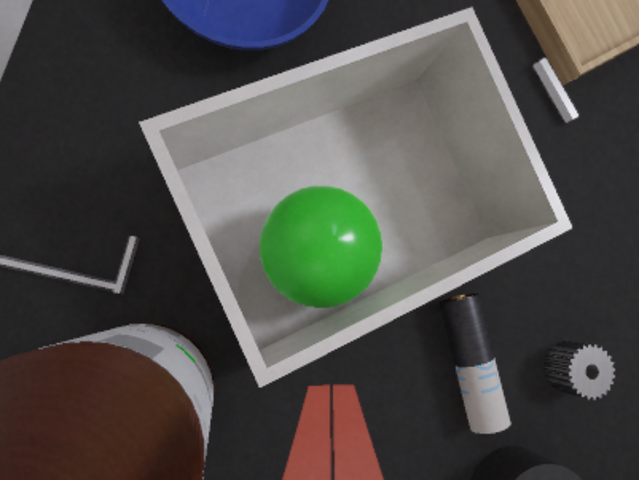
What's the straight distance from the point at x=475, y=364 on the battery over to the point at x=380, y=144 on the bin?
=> Approximately 5 in
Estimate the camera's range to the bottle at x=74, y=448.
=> Approximately 3.6 in
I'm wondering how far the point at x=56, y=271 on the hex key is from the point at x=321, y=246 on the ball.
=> Approximately 5 in
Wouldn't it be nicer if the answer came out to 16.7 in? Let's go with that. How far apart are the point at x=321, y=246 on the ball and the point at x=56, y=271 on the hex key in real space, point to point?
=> Approximately 5 in
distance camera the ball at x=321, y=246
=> Approximately 7.8 in
